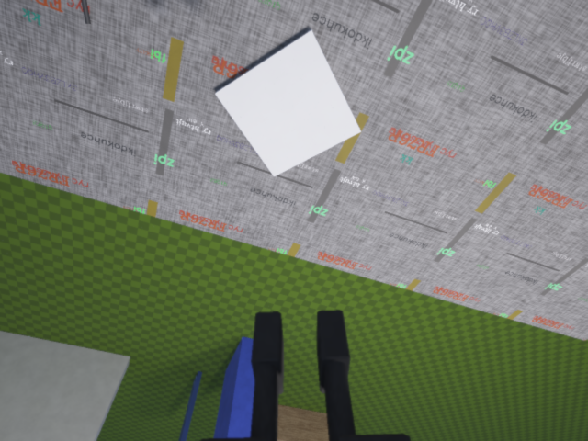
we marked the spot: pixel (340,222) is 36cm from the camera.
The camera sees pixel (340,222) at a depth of 36cm.
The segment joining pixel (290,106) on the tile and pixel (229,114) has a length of 5.5cm.
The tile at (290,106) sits 27.8cm from the camera.
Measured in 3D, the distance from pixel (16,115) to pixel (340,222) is 31.6cm.
